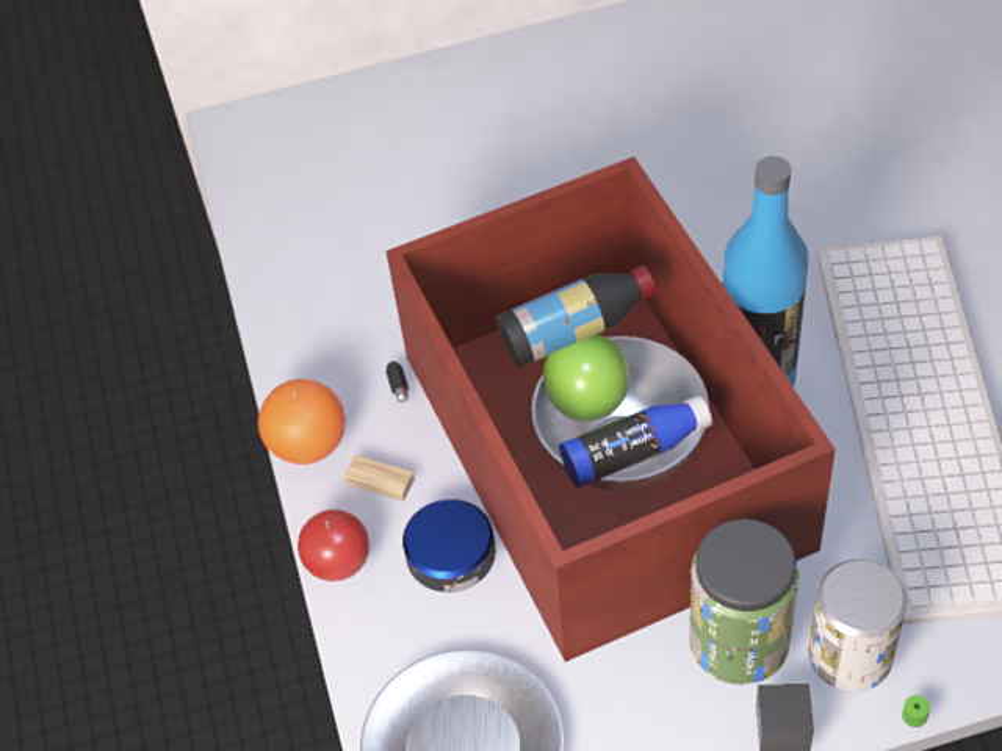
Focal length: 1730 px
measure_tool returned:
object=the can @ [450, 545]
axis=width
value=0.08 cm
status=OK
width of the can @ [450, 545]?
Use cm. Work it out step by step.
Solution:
0.08 cm can't be right, so I'll go by the picture.
Distance ≈ 158.6 cm
Edge pixels: (406, 556), (493, 534)
Span in pixels = √((493 − 406)² + (556 − 534)²) = 90 px
Real span = distance × span in pixels / focal length = 158.6 × 90 / 1730 = 8.3 cm
